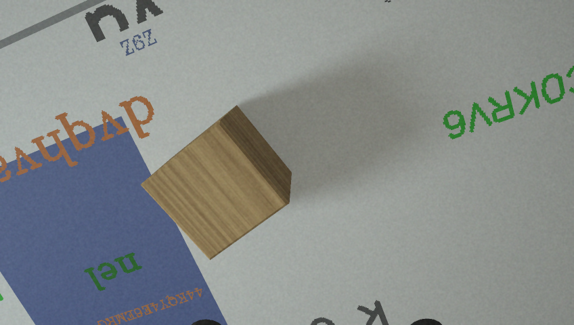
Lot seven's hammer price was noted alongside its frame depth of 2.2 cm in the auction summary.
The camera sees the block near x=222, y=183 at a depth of 17.5 cm.
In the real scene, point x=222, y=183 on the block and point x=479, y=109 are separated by 13.8 cm, point to point.
